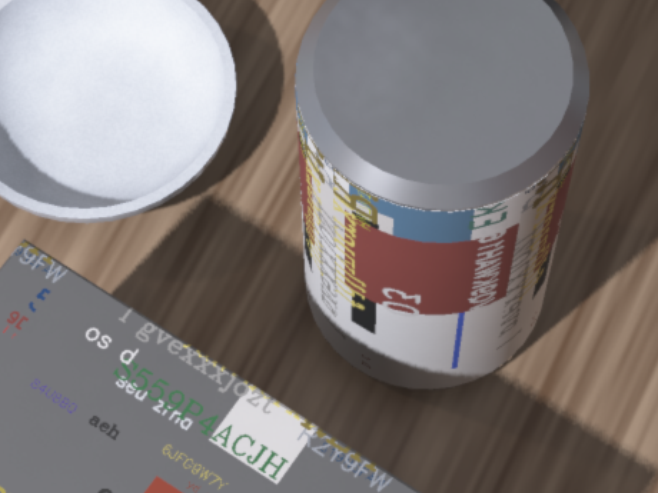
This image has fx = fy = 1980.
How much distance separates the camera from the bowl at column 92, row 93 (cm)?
Close to 57.3 cm.

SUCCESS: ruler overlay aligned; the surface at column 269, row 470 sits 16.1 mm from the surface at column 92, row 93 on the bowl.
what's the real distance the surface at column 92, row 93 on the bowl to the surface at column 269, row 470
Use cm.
Roughly 16.1 cm. The 16.1 mm figure must have the wrong number or unit.

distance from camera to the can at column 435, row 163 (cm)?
43.1 cm or so.

